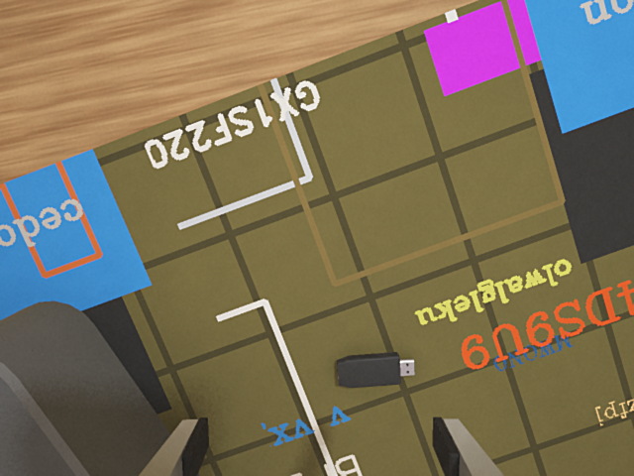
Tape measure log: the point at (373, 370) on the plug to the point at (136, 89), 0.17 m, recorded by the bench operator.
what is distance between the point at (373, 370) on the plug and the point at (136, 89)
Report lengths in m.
0.17 m
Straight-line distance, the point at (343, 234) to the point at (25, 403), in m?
0.143 m
